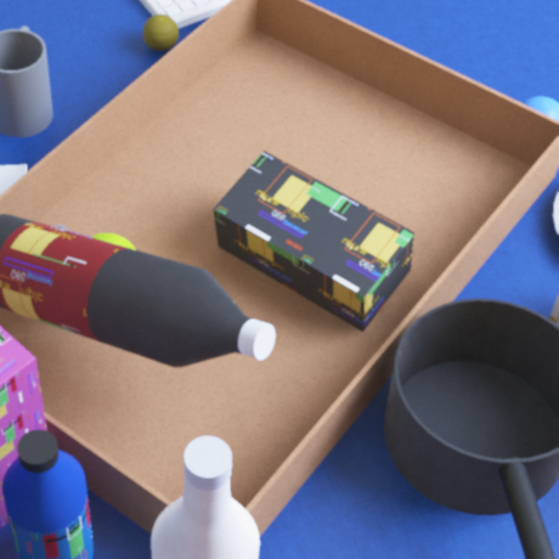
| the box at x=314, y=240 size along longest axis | 19cm |
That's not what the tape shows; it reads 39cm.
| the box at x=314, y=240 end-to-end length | 39cm |
